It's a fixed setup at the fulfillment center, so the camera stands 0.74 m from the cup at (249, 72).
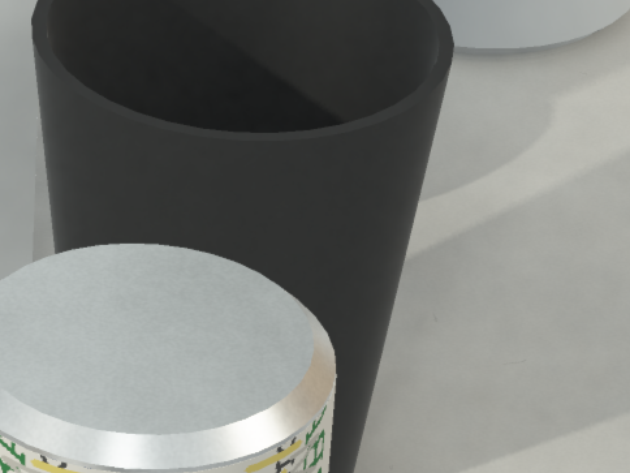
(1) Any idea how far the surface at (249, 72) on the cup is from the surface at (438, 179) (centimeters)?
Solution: 10.8
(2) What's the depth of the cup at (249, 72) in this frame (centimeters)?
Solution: 74
